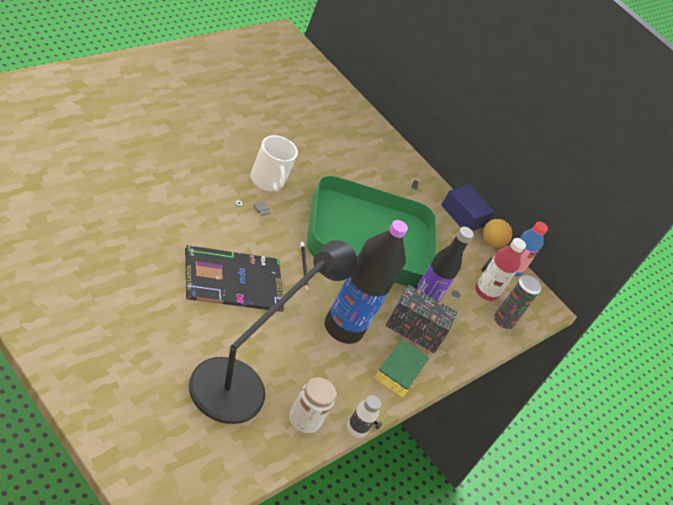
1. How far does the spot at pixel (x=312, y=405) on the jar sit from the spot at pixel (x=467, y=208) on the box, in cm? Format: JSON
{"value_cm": 79}
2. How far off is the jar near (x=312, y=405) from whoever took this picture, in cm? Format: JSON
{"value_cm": 184}
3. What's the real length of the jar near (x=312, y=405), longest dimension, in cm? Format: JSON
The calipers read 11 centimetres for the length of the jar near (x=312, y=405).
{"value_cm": 11}
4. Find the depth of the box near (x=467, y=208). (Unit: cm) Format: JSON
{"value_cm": 248}
